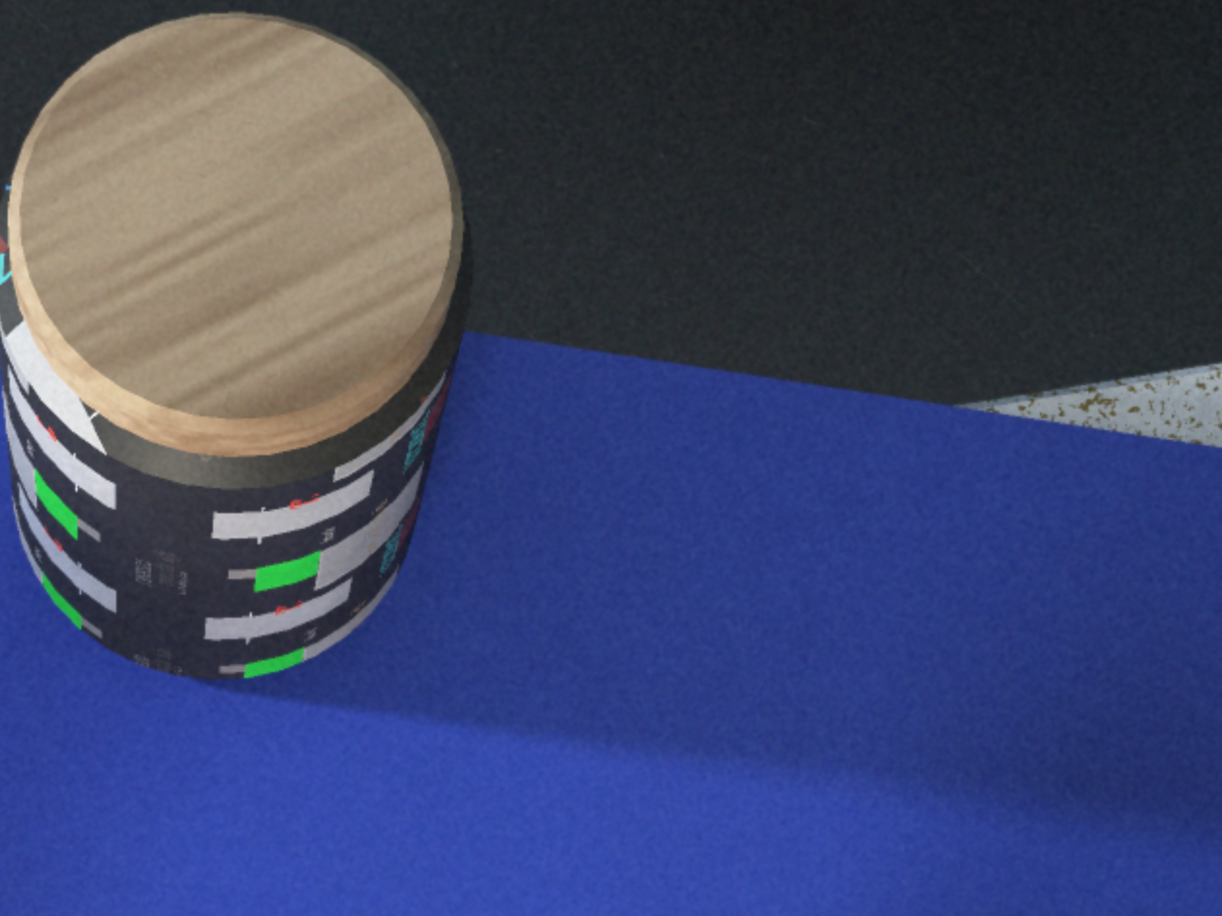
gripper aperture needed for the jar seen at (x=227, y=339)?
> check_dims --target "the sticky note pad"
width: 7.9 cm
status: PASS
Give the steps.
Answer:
Distance from the camera ≈ 61.1 cm
Opposite edges: (0, 366), (463, 324)
Span in pixels = sqrt((463 - 0)^2 + (366 - 324)^2) = 465 px
Focal length ≈ 3660 px
Physical span = distance from the camera * span in pixels / focal length = 61.1 * 465 / 3660 = 7.8 cm
